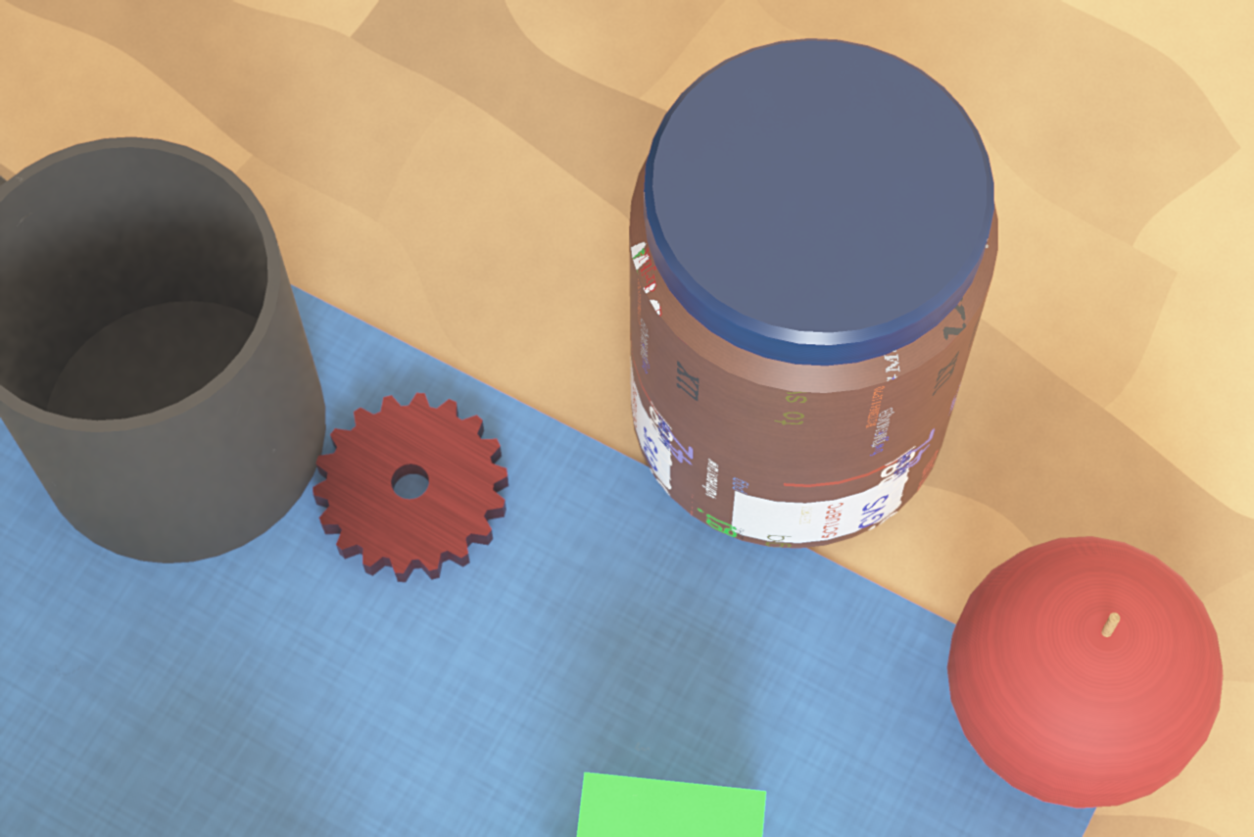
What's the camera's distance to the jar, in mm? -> Approx. 516 mm
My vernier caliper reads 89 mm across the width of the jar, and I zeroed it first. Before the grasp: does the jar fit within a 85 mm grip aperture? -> No
